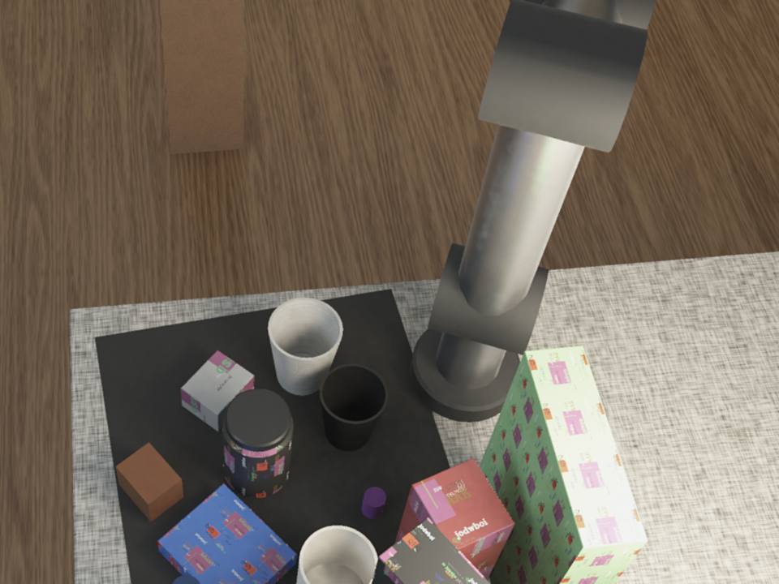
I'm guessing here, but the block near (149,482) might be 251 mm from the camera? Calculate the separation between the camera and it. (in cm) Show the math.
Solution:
Actual size ≈ 7.1 cm
Edge pixels: (129, 457), (171, 506)
Size in the image = √((171 - 129)² + (506 - 457)²) = 65 px
Focal length ≈ 1140 px
Depth = focal length · actual size / size in the image = 1140 · 7.1 / 65 = 124.5 cm
